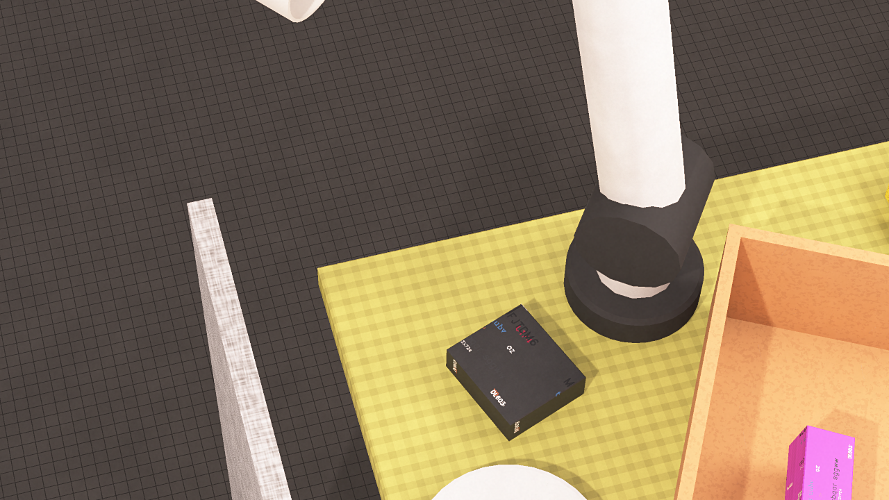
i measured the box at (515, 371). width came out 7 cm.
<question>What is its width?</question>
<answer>7 cm</answer>
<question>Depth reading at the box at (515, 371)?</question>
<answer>142 cm</answer>
